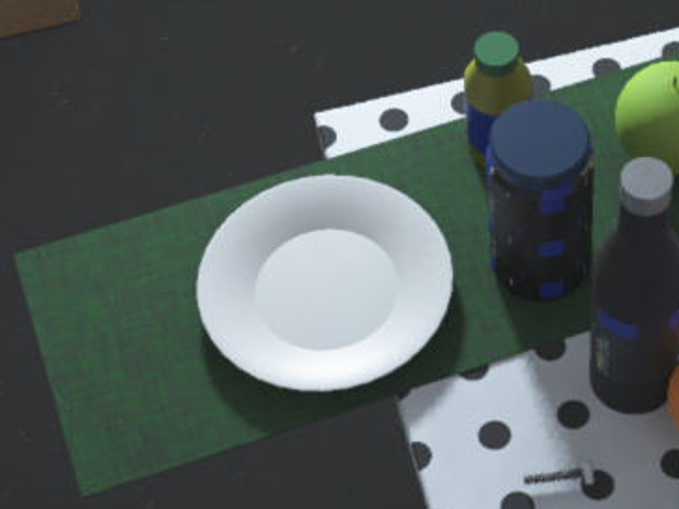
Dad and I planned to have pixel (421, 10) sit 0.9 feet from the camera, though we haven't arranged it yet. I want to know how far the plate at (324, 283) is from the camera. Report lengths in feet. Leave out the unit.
4.5
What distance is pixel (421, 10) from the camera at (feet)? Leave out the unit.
8.5
